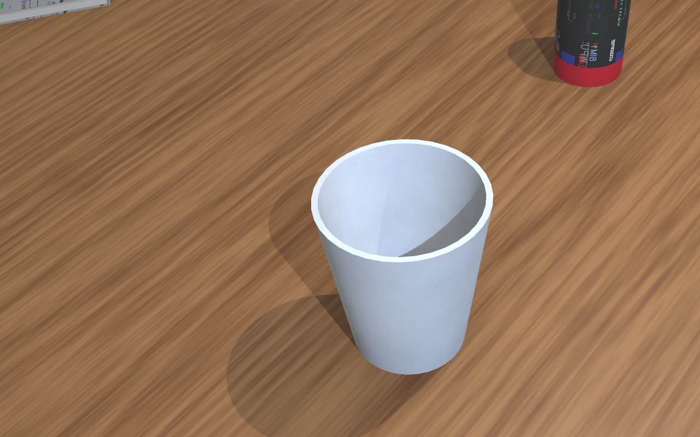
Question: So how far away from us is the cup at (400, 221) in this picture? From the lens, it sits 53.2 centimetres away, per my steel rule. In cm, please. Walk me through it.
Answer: Distance = 53.2 cm (given)
Answer: 53.2 cm
